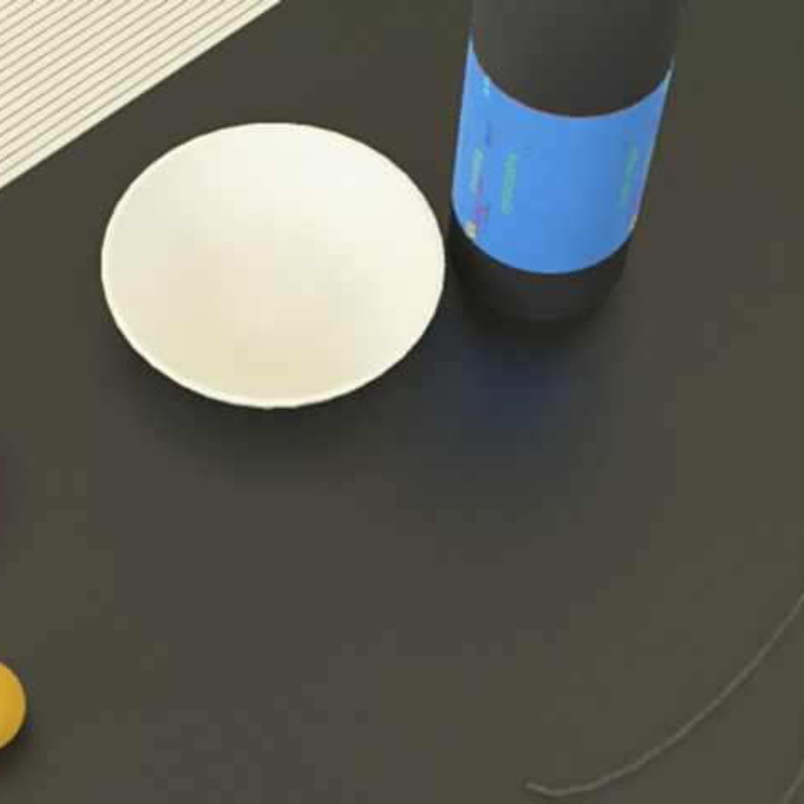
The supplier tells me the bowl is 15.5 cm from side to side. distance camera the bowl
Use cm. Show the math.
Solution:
True size ≈ 15.5 cm (from the question)
Opposite edges: (103, 265), (443, 265)
Size in the image = 443 - 103 = 340 px
Focal length ≈ 2180 px
Depth = focal length * true size / size in the image = 2180 * 15.5 / 340 = 99.4 cm
